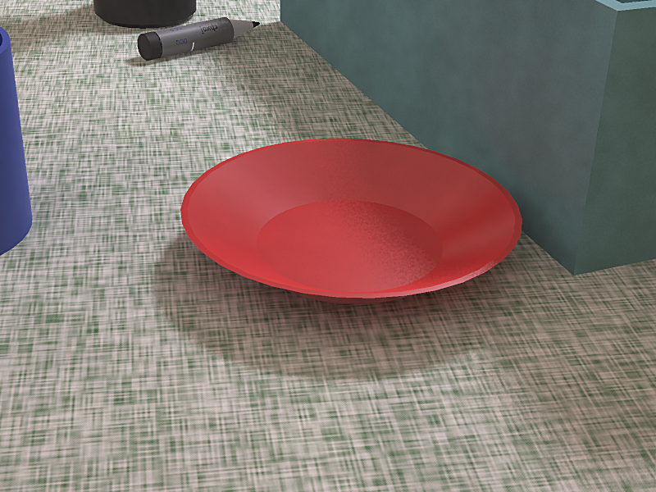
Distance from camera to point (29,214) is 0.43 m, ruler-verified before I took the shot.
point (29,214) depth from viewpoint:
0.43 m.
